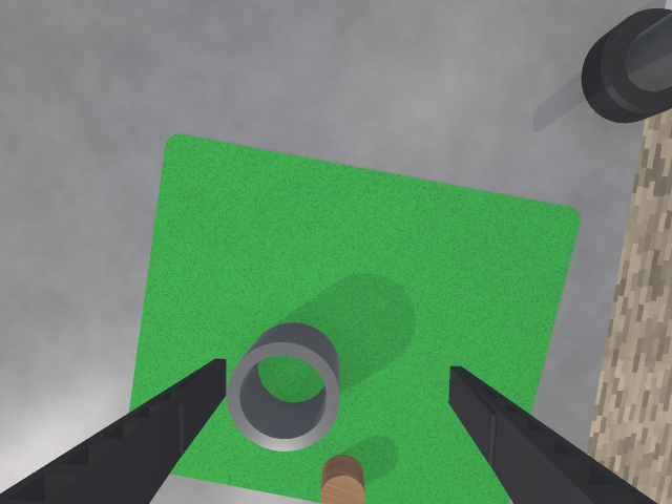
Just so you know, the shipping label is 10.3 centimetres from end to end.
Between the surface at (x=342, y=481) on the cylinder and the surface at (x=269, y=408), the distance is 10.1 centimetres.
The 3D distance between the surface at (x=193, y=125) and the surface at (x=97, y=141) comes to 10 centimetres.
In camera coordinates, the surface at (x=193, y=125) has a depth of 24.9 centimetres.
